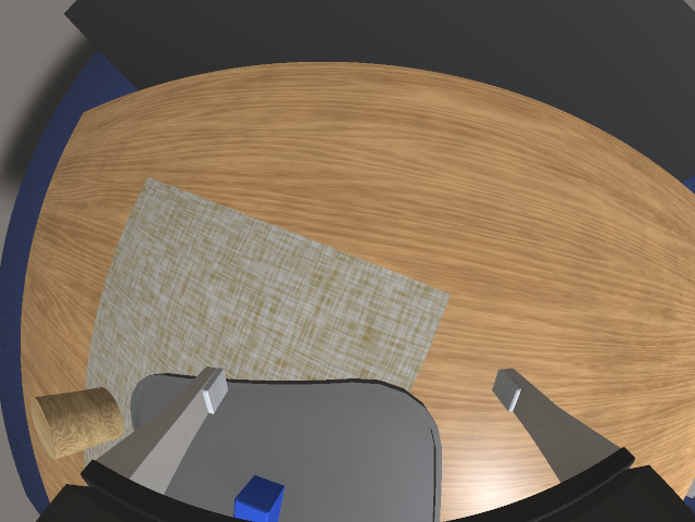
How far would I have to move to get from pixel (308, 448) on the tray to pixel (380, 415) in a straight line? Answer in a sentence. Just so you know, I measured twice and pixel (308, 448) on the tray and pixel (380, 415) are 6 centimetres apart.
It comes to 6 centimetres.
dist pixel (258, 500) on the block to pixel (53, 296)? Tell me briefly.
41 centimetres
